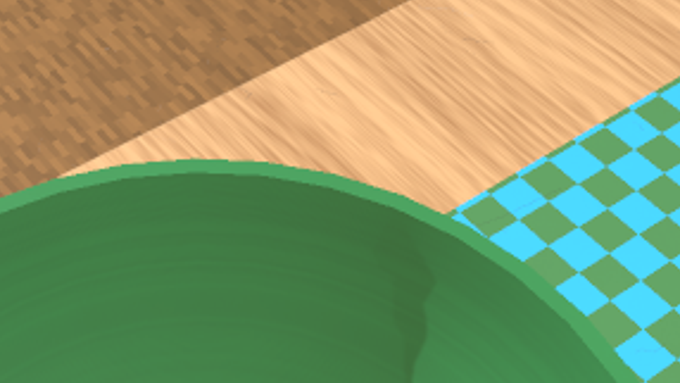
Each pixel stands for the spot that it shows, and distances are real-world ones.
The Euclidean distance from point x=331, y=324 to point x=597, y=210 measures 7.7 cm.
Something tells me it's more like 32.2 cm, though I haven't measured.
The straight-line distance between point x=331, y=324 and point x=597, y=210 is 7.7 cm.
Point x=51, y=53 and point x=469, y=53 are 124.7 cm apart.
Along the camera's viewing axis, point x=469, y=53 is 28.6 cm out.
